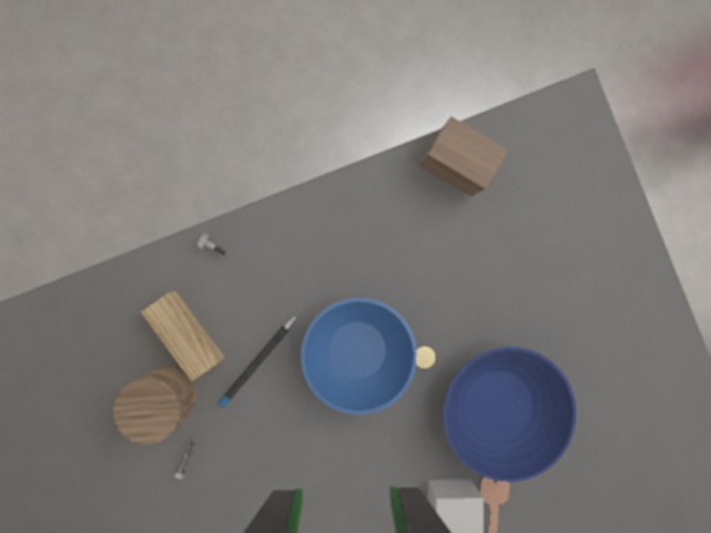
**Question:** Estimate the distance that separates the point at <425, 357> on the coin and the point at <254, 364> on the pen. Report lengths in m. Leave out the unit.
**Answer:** 0.157

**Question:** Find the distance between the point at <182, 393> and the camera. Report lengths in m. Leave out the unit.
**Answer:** 0.436

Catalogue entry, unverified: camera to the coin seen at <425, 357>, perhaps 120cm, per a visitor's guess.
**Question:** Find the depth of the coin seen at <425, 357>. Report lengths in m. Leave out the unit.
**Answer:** 0.482

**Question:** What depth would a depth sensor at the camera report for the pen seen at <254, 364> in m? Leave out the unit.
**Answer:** 0.469

